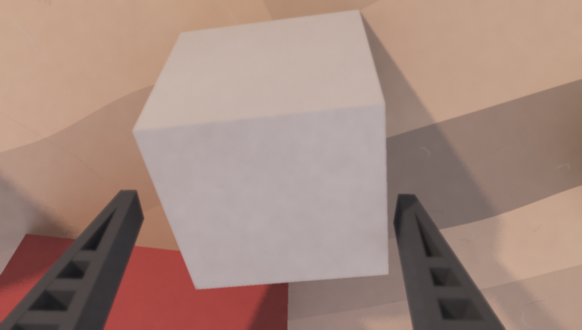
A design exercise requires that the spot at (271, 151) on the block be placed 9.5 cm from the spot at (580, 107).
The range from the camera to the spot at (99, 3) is 13.9 cm.
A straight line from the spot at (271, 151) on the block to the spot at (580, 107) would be 11.3 cm long.
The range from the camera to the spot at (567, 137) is 16.5 cm.
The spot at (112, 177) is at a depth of 17.8 cm.
